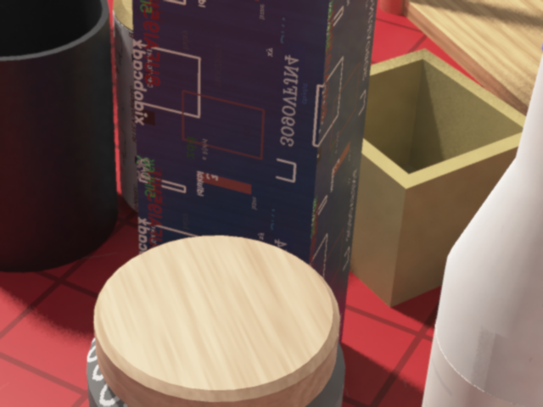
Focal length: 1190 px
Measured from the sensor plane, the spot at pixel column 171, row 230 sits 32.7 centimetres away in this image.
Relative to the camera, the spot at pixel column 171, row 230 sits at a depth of 32.7 centimetres.
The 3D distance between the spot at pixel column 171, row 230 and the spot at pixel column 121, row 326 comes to 10.1 centimetres.
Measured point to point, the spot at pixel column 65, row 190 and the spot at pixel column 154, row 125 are 9.8 centimetres apart.
